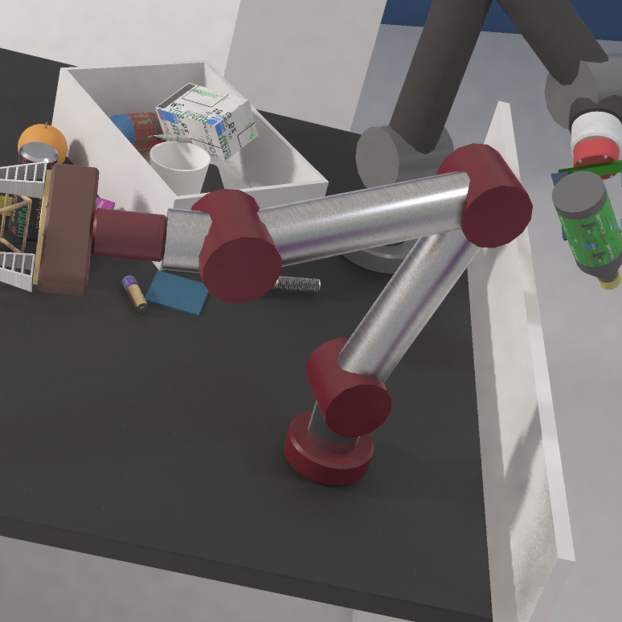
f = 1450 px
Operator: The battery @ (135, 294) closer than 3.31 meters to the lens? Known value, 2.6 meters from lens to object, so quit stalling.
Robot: Yep
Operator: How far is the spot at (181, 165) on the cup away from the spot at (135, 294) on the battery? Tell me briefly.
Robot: Straight line: 0.4 meters.
